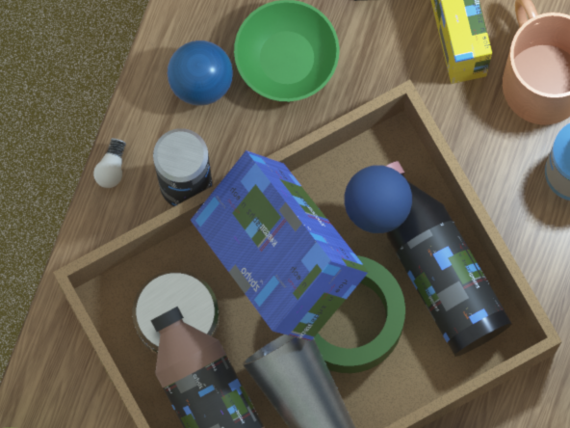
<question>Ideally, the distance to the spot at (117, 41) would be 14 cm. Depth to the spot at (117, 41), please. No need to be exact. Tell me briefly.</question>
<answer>The range from the camera to the spot at (117, 41) is 350 cm.</answer>
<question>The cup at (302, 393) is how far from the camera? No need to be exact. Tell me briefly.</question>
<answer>The cup at (302, 393) sits 270 cm from the camera.</answer>
